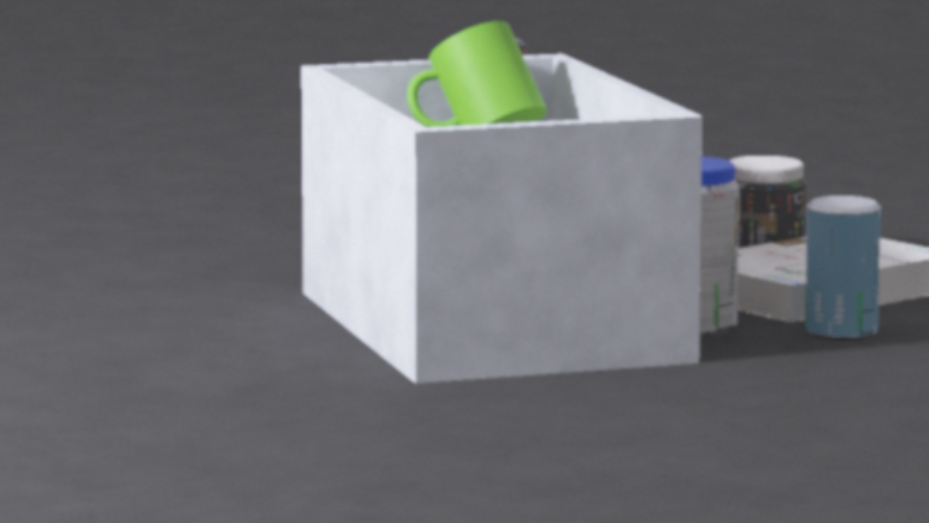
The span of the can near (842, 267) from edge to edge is 0.06 metres.
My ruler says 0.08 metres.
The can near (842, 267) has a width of 0.08 metres.
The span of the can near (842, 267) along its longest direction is 0.16 metres.
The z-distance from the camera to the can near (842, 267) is 4.09 metres.
